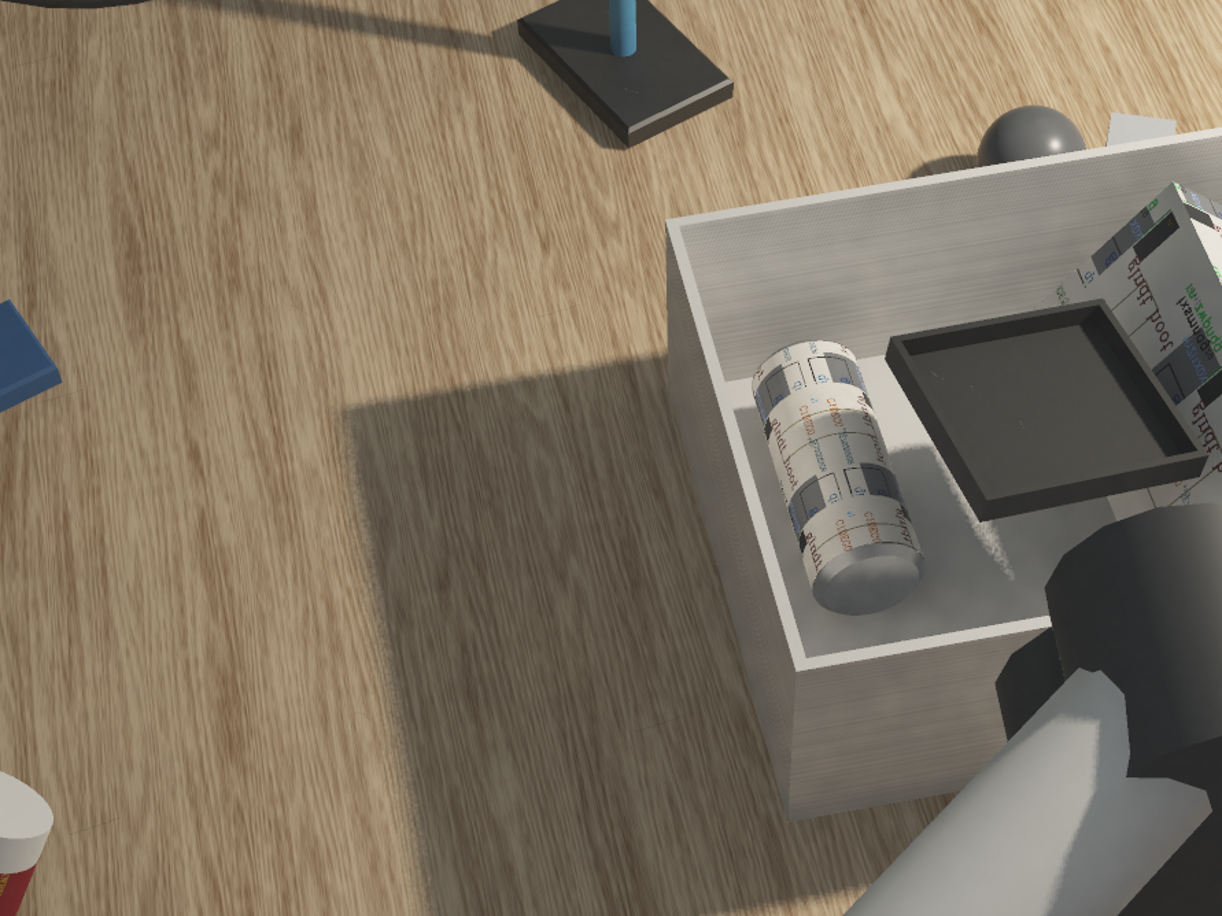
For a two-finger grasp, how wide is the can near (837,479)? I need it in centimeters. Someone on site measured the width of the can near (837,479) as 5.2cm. 5.2cm
